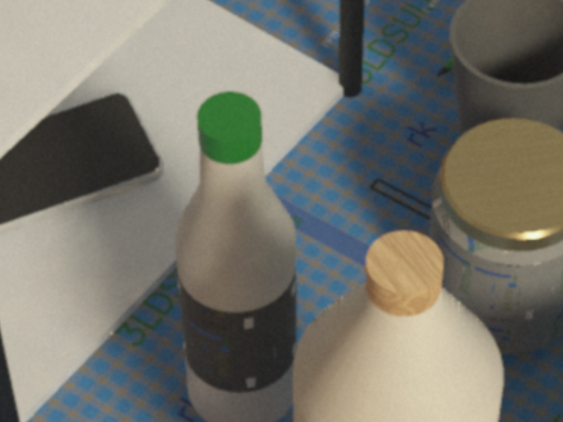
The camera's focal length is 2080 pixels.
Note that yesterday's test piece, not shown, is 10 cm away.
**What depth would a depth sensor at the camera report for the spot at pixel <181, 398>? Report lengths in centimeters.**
About 113.7 cm.

